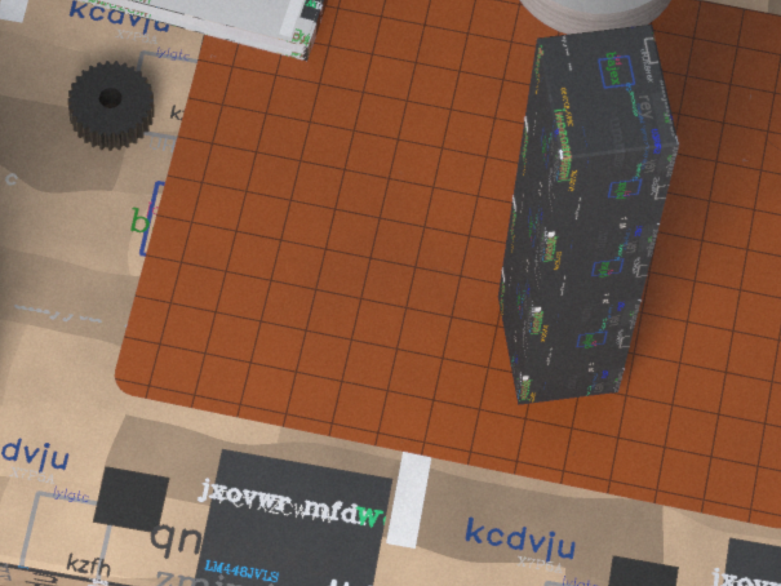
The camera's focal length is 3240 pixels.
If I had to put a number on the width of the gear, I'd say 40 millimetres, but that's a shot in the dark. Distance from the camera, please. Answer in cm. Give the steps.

True size ≈ 3.1 cm
Endpoints: (69, 108), (153, 103)
Size in the image = √((153 - 69)² + (108 - 103)²) = 84 px
Depth = focal length × true size / size in the image = 3240 × 3.1 / 84 = 119.6 cm
